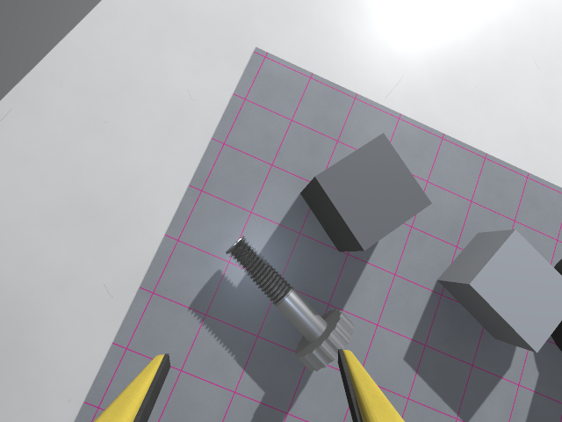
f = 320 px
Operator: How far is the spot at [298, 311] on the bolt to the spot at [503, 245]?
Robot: 13.5 centimetres
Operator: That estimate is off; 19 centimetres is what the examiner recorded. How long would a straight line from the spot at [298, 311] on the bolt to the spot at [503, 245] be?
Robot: 19 centimetres
